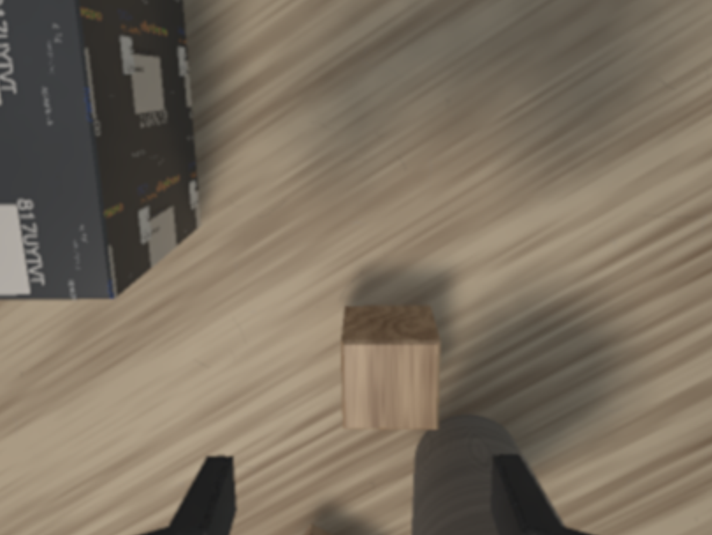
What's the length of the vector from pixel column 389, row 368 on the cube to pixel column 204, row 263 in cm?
8.9cm or so.
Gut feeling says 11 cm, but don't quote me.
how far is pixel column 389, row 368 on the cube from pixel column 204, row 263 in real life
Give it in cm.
I get 8.9cm.
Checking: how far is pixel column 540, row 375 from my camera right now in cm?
25.4cm.
